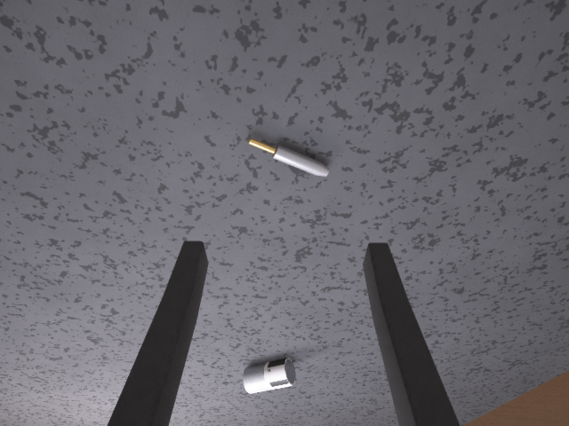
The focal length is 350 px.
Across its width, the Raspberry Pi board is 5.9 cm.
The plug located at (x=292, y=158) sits 22.4 cm from the camera.
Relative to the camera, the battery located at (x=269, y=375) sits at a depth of 44.3 cm.
